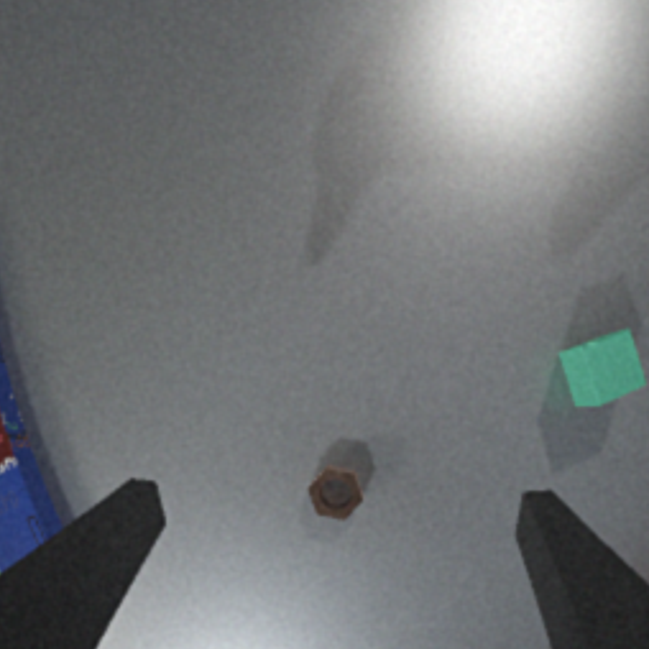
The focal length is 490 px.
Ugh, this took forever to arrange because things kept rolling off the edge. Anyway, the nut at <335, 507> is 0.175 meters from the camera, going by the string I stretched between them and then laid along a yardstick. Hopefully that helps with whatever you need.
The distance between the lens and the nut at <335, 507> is 0.175 meters.
